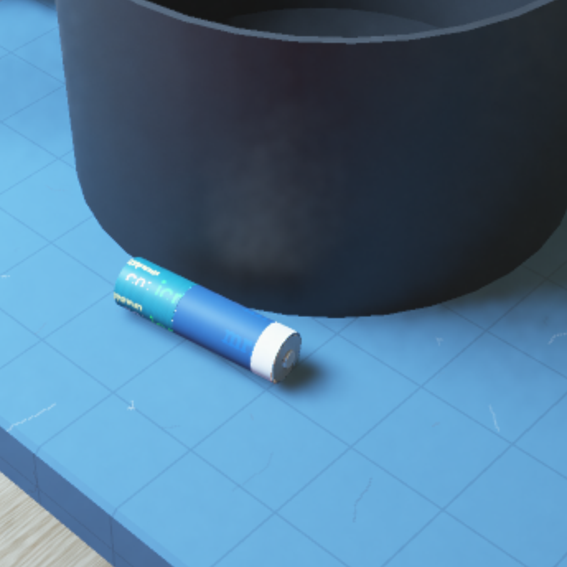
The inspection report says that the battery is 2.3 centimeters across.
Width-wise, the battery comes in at 2.3 centimeters.
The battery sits 65.4 centimeters from the camera.
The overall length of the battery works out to 8.9 centimeters.
